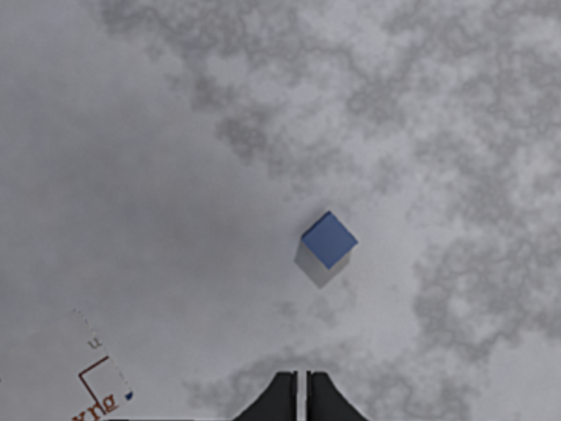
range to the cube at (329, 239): 25.8 cm
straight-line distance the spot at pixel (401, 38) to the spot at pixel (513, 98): 6.4 cm
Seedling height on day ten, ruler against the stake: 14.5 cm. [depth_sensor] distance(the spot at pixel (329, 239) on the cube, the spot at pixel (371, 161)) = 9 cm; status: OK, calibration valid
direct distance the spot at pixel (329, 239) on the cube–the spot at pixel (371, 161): 9 cm
